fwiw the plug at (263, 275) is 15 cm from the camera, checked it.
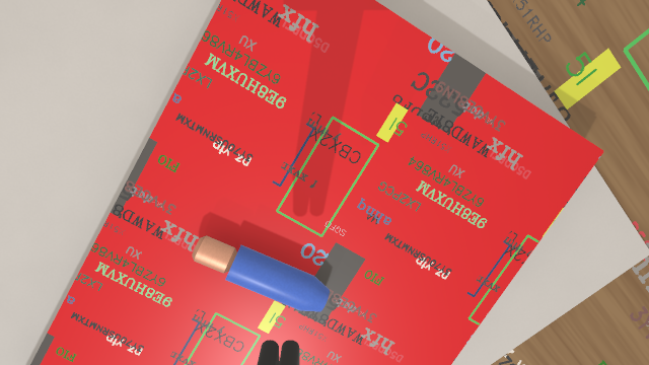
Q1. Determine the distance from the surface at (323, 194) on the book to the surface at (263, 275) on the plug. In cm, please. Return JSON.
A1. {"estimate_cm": 3.7}

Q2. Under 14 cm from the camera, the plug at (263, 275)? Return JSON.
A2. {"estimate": false}

